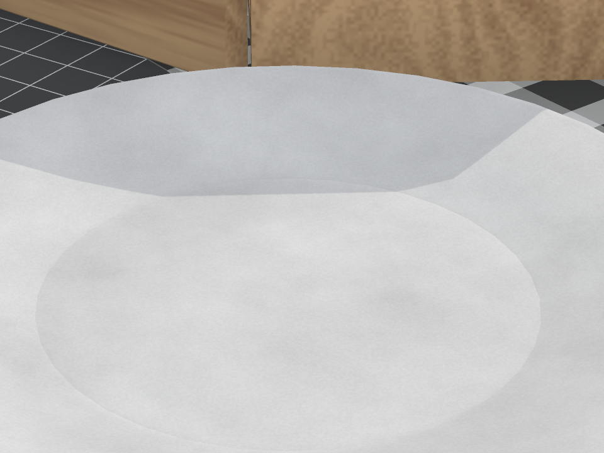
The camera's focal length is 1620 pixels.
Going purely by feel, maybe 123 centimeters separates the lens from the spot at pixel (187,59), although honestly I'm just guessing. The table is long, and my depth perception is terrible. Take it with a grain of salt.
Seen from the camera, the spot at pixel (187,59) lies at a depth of 63 centimeters.
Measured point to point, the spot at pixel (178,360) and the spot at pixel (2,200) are 10 centimeters apart.
